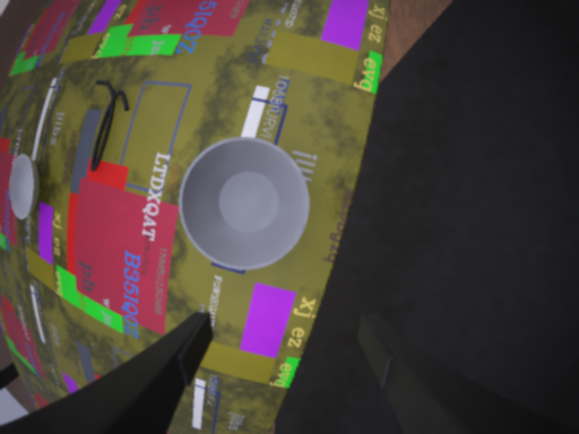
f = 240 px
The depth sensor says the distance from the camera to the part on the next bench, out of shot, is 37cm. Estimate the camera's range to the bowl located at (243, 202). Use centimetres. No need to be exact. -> 25
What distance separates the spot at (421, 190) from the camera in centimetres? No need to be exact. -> 41
